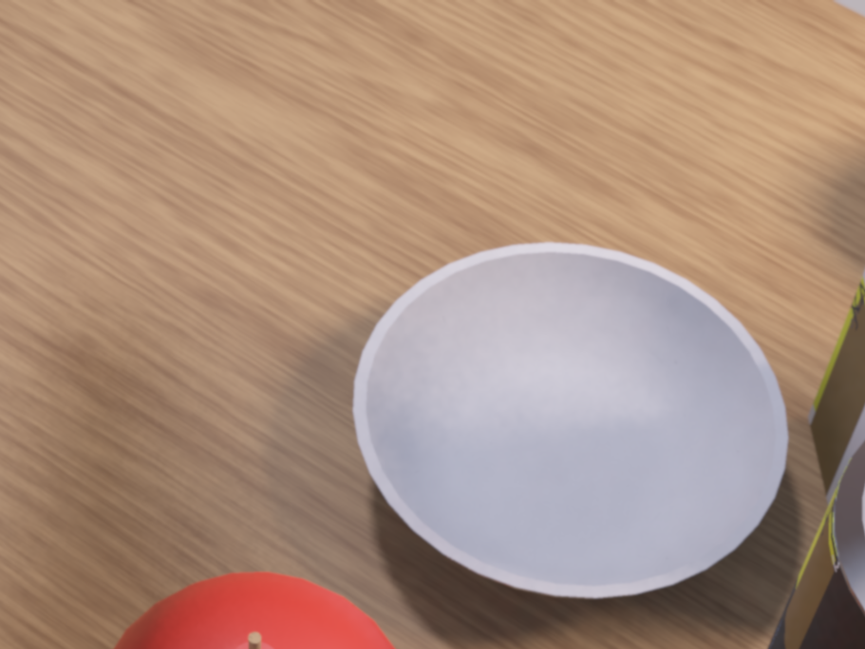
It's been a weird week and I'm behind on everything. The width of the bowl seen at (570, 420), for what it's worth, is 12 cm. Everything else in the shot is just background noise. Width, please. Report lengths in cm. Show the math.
True size: about 12.0 cm, as given
No estimate is needed, so the answer is 12.0 cm.
